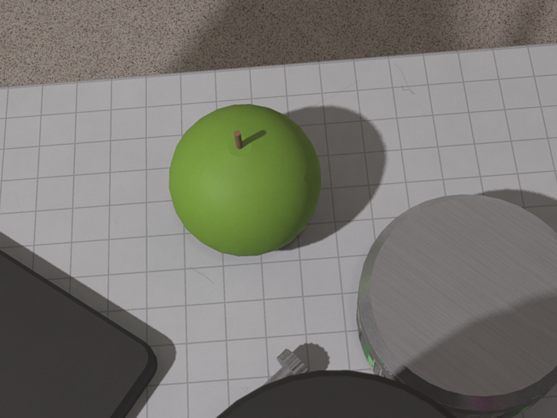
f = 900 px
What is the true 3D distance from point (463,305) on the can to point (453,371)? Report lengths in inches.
1 inch
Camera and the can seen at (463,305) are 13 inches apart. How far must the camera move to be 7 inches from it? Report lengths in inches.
6 inches
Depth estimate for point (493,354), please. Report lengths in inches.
13 inches
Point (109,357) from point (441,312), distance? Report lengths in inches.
5 inches
